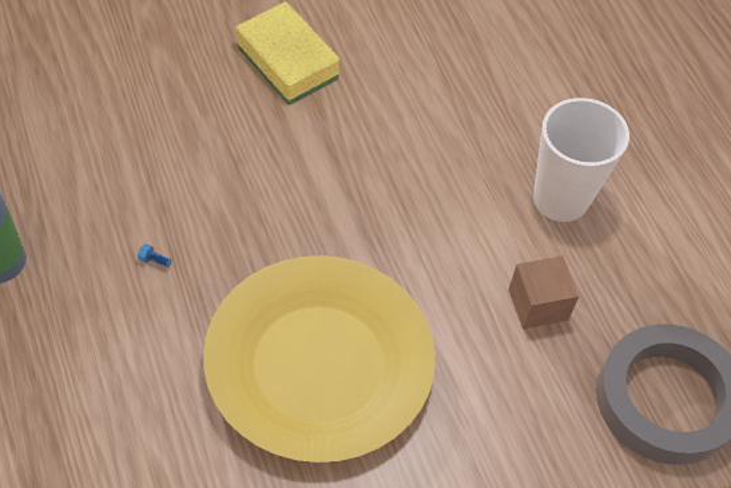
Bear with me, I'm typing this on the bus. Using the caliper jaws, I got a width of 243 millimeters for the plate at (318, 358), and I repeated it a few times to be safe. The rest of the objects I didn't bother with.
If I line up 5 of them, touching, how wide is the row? 1215 millimeters.
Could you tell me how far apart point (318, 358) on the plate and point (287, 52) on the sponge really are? 410 millimeters.
